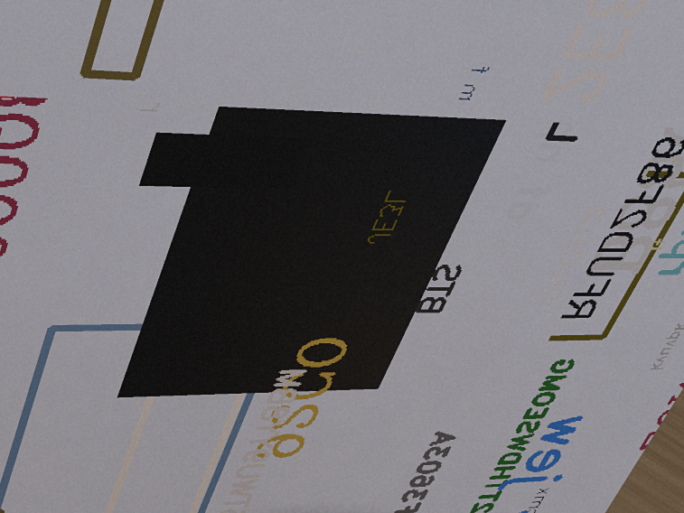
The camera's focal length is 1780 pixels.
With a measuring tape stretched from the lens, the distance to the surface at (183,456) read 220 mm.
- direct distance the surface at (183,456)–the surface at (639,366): 63 mm
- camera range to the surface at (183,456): 220 mm
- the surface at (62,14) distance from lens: 167 mm
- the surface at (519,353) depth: 228 mm
